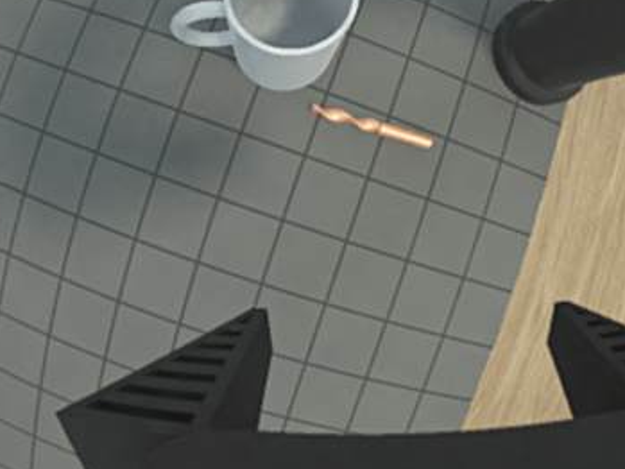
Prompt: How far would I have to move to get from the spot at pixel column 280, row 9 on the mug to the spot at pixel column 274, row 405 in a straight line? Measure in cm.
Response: 30.1cm

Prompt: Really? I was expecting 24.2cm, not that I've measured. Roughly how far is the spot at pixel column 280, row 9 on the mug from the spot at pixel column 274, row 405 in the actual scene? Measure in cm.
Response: 30.1cm

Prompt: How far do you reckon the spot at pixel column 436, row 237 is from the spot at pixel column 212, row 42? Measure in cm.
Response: 21.9cm

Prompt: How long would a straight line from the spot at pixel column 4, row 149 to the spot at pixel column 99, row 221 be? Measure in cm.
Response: 10cm

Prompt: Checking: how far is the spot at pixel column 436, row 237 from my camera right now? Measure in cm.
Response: 36.8cm

